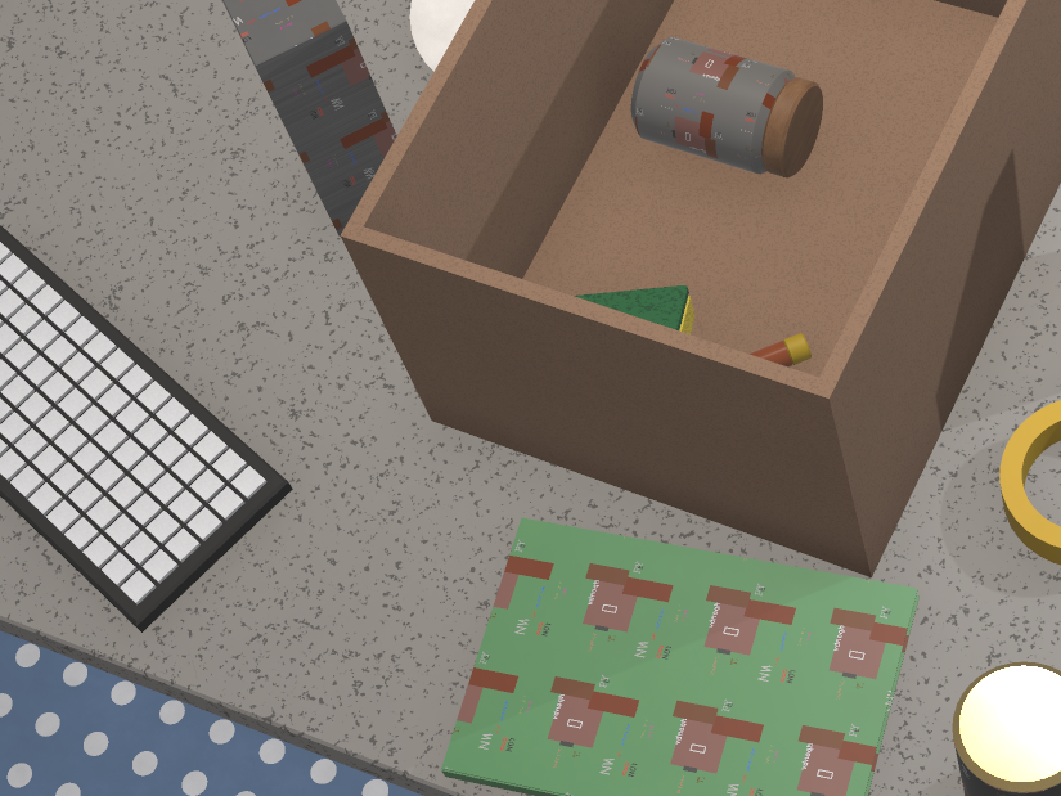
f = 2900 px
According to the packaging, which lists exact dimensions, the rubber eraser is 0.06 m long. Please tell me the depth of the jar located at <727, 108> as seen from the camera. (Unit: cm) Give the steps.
True size ≈ 11.8 cm
Endpoints: (635, 81), (816, 134)
Size in the image = √((816 - 635)² + (134 - 81)²) = 189 px
Distance from the camera = focal length · true size / size in the image = 2900 · 11.8 / 189 = 181.1 cm
